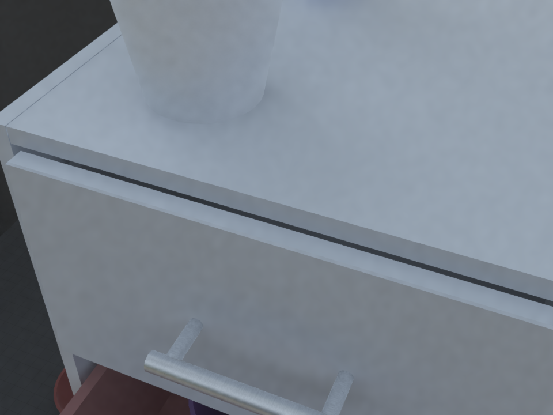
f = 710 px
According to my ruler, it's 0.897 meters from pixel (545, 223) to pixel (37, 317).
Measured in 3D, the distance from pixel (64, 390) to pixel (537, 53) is 0.74 meters.
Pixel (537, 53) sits 0.492 meters from the camera.
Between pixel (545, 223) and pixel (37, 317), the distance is 0.897 meters.
